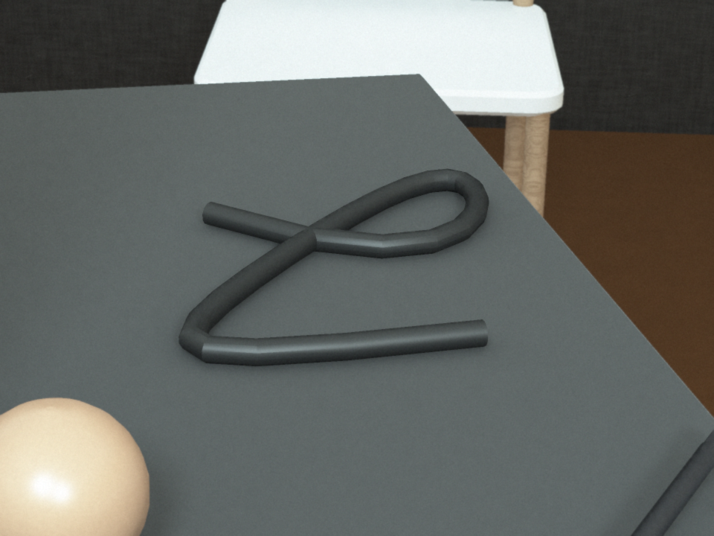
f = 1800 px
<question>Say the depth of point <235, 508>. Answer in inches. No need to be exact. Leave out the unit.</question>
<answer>14</answer>
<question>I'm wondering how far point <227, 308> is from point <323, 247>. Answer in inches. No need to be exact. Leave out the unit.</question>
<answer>2</answer>
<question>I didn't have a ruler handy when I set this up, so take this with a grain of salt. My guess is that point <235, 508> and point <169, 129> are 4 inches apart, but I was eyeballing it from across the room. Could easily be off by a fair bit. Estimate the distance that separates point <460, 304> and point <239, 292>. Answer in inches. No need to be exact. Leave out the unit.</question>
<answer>2</answer>
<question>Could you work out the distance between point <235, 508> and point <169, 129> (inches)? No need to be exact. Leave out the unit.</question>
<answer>9</answer>
